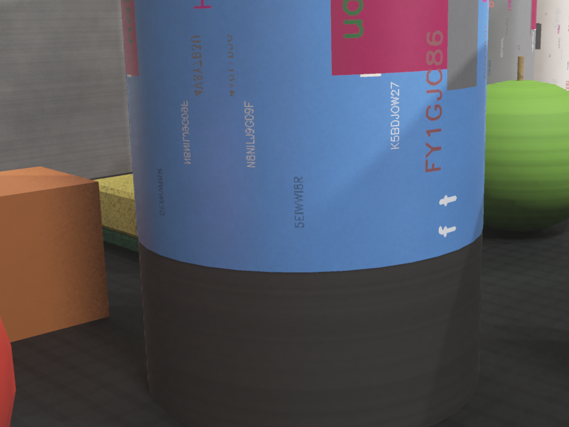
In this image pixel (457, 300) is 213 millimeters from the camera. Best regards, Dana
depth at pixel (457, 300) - 213 millimeters.
